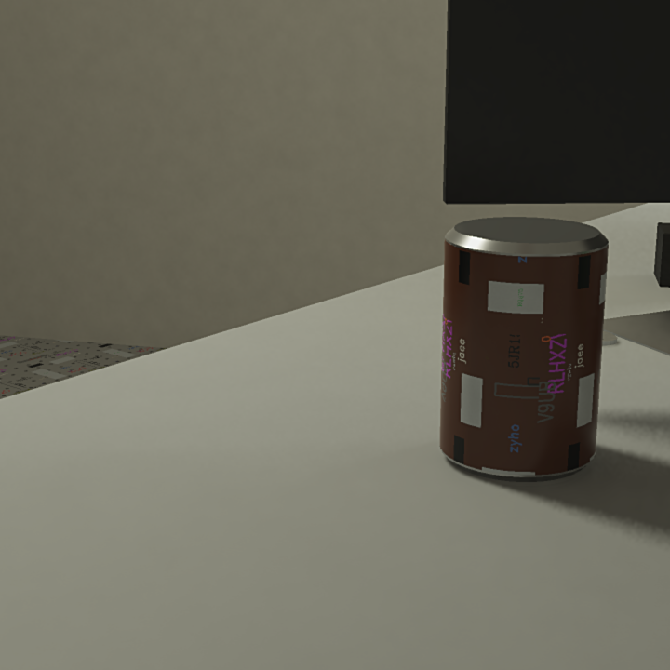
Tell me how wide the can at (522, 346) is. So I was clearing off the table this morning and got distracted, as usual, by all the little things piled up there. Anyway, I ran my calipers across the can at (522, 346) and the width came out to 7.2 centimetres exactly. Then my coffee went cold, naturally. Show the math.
Real span = 7.2 cm (as stated)
No estimate is needed, so the answer is 7.2 cm.
